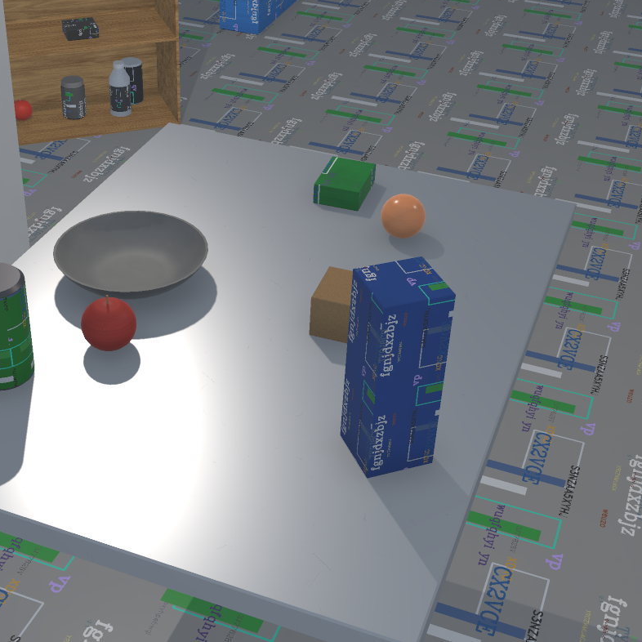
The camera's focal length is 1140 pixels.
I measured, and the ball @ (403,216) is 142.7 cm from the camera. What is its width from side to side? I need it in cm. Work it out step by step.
Depth ≈ 142.7 cm, as given
Edge pixels: (381, 216), (425, 216)
Span in the image = 425 - 381 = 44 px
Real span = depth * span in the image / focal length = 142.7 * 44 / 1140 = 5.5 cm
